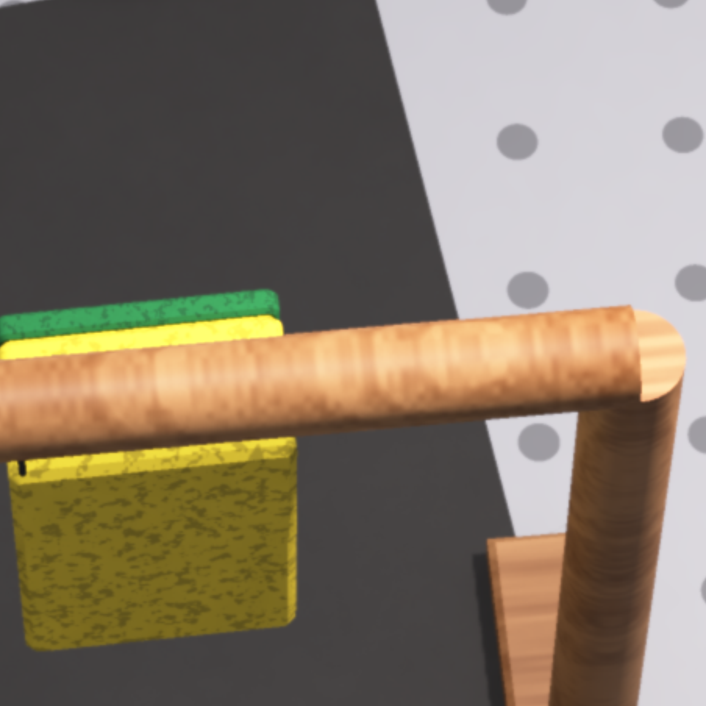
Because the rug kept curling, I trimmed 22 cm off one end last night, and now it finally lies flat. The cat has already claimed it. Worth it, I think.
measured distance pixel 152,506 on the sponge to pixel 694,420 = 29.5 cm
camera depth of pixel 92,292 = 148.3 cm
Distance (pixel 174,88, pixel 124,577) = 30 cm
